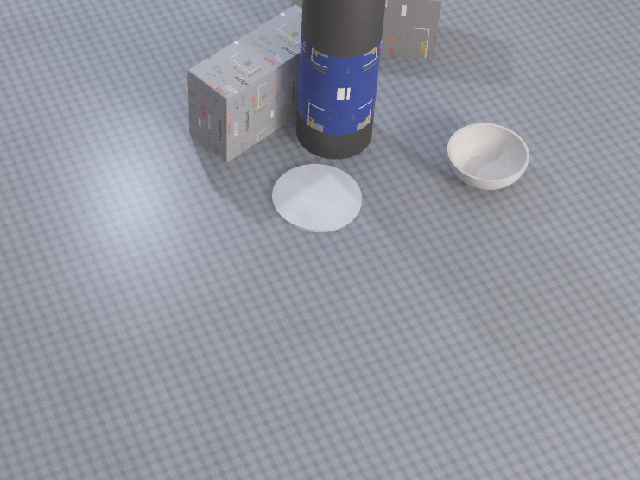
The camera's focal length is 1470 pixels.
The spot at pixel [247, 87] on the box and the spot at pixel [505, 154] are 0.31 meters apart.
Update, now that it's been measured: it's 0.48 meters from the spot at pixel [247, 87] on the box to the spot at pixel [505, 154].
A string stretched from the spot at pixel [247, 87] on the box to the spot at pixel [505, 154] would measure 0.48 meters.
